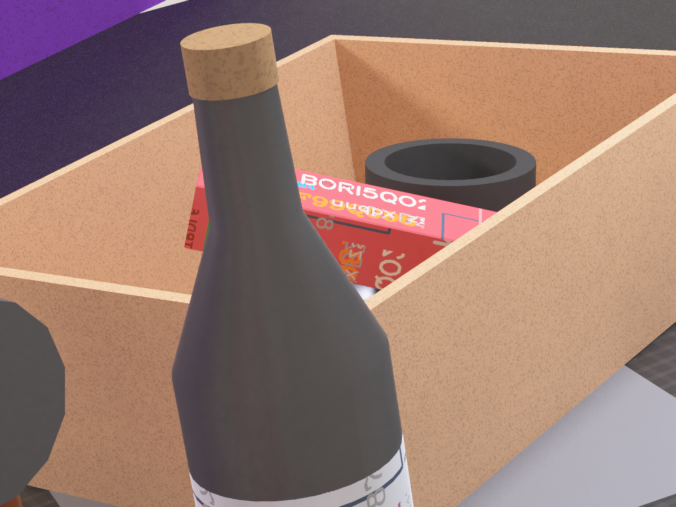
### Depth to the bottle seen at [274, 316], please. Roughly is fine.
Around 0.68 m.

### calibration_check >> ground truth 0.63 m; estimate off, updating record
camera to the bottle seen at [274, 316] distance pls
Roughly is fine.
Depth: 0.63 m.

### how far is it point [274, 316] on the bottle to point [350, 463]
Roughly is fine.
It comes to 0.05 m.

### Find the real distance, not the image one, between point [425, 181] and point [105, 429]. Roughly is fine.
I get 0.22 m.

